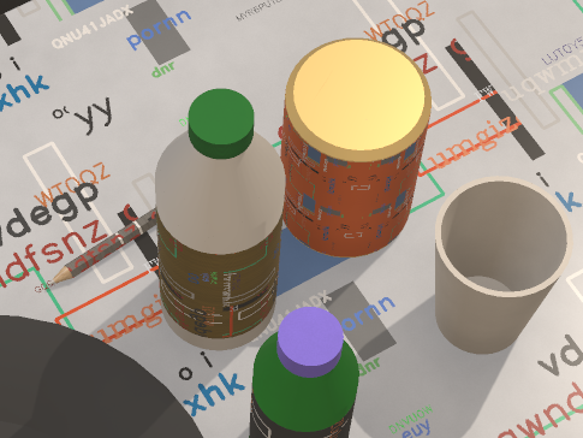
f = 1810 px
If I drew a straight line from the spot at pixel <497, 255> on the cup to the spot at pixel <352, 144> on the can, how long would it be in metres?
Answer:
0.12 metres
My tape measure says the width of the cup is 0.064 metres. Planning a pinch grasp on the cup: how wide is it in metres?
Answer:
0.064 metres
